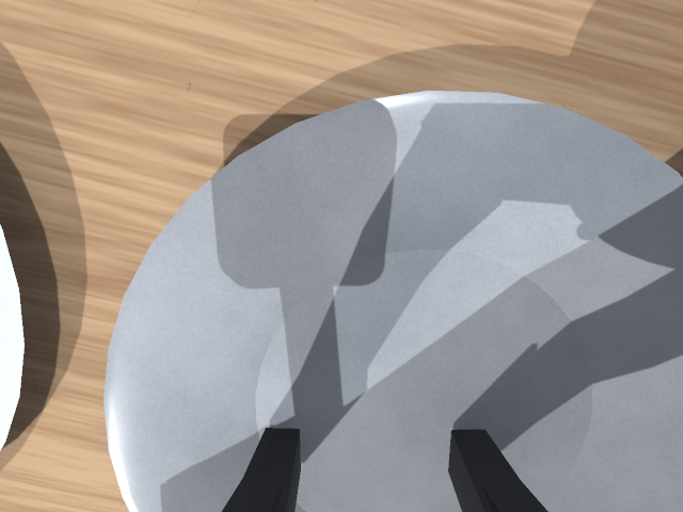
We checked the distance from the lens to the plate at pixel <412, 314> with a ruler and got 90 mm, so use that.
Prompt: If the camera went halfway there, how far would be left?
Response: 45 mm

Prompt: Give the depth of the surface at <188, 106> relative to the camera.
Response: Approx. 84 mm

